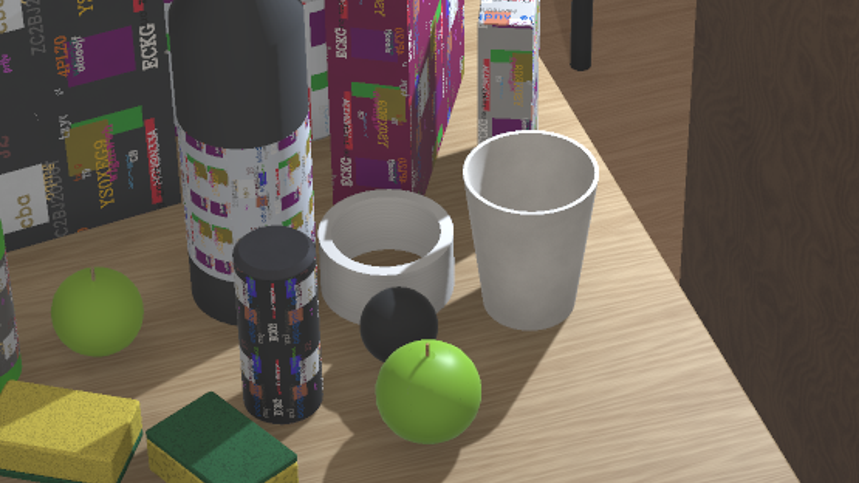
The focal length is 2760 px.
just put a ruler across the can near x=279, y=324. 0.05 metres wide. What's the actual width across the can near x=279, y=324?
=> You said it's 0.05 metres.
